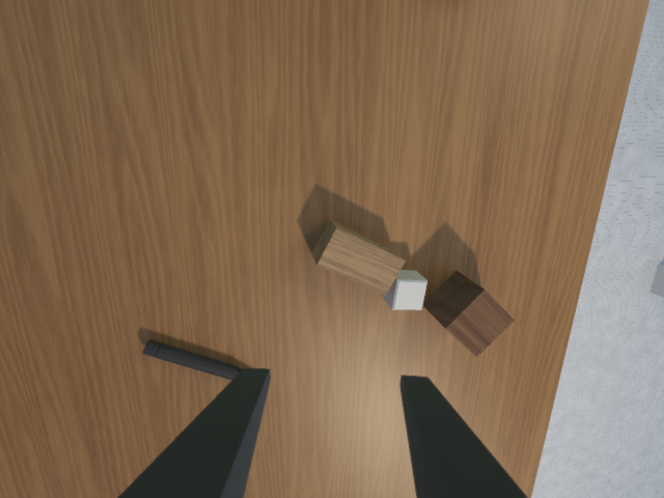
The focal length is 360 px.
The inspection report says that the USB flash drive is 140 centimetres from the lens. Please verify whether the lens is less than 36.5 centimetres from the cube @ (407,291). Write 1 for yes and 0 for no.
1
